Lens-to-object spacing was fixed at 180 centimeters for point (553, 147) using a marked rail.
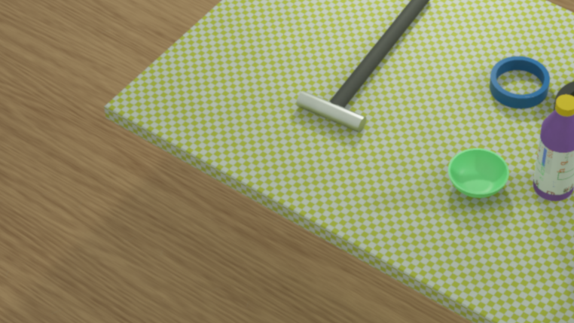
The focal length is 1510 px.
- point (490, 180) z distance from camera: 189 centimeters
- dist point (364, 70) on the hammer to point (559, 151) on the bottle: 32 centimeters
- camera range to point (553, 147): 180 centimeters
